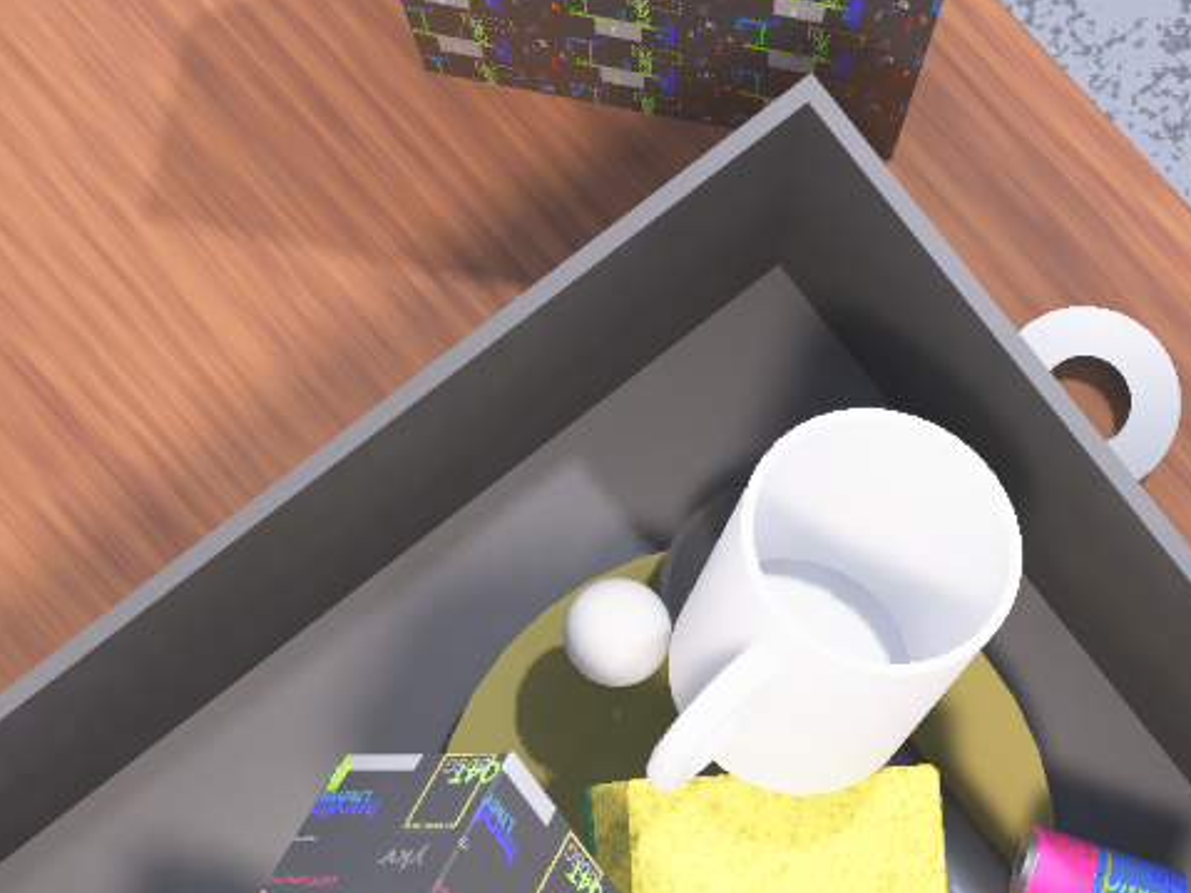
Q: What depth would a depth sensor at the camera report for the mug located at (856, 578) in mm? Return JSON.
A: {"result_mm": 815}
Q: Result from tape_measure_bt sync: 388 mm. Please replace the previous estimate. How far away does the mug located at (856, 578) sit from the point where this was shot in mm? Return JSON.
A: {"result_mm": 388}
